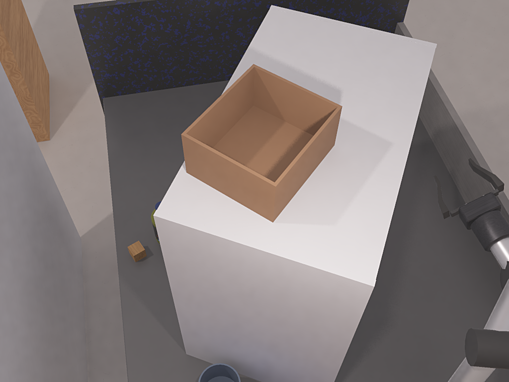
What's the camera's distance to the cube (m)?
1.343
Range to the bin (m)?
0.862
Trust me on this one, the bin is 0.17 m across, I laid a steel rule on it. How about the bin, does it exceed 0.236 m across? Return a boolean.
false
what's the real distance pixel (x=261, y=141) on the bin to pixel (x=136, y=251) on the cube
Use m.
0.581
